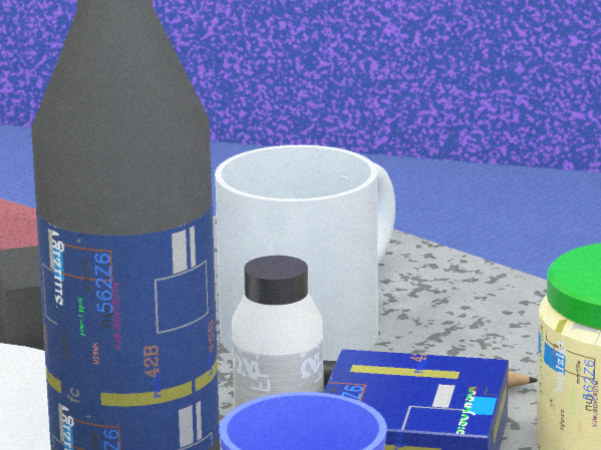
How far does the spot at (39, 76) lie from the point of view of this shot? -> Around 373 cm.
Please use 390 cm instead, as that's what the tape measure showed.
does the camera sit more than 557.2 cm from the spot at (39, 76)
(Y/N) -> N.
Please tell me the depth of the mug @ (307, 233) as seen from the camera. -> Around 127 cm.
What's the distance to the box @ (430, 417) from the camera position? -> Around 116.3 cm.
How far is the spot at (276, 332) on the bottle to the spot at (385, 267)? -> Around 25.6 cm.
